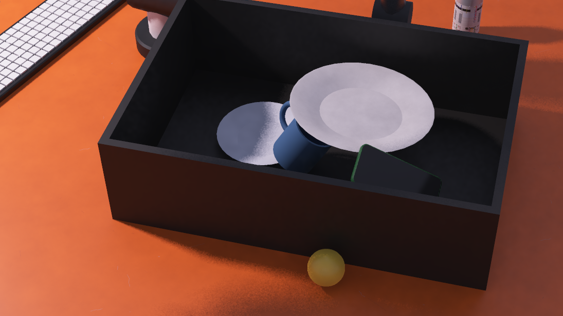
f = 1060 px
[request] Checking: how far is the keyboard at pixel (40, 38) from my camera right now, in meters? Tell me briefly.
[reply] About 2.03 m from the camera.
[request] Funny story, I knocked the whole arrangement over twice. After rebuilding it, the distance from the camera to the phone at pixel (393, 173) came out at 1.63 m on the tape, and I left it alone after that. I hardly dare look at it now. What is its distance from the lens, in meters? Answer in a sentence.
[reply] That's 1.63 m.
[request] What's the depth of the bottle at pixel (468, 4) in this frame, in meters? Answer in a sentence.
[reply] The depth is 1.96 m.
